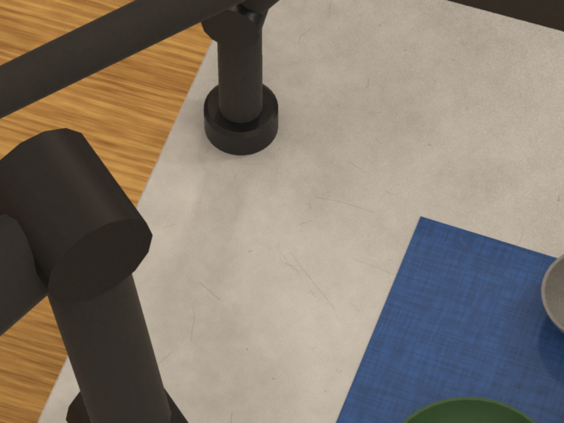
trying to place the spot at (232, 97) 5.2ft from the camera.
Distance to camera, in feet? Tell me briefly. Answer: Somewhere near 7.2ft.
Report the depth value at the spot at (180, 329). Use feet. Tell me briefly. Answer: 7.1ft, roughly.
